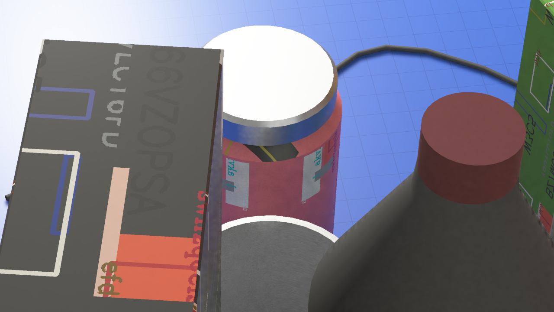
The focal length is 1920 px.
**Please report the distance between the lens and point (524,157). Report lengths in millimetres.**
885 millimeters

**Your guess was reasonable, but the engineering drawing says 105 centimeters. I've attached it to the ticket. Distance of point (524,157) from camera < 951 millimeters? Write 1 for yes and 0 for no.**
0

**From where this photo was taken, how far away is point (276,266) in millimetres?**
959 millimeters

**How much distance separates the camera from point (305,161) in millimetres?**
987 millimeters

